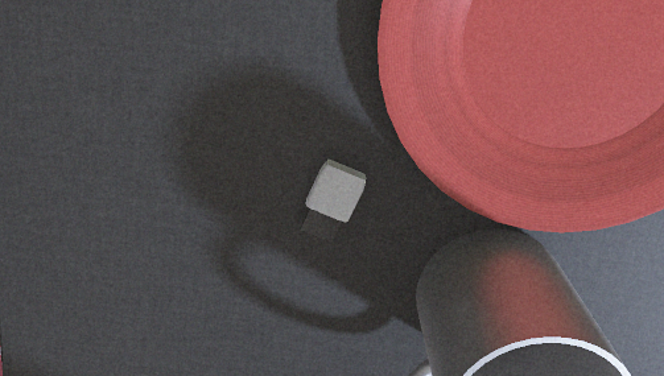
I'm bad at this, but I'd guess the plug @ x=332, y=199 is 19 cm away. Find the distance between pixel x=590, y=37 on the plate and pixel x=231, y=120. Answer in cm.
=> 19.1 cm
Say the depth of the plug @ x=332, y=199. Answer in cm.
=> 37.8 cm
